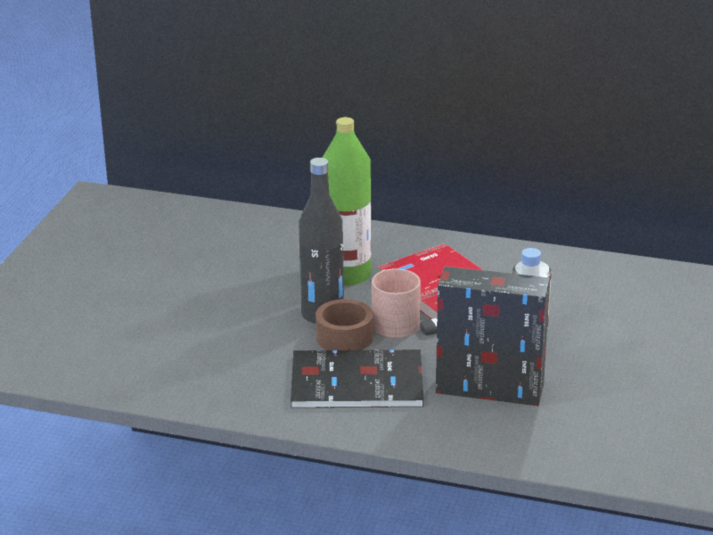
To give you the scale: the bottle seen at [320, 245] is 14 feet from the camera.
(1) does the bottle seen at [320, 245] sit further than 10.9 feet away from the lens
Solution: yes
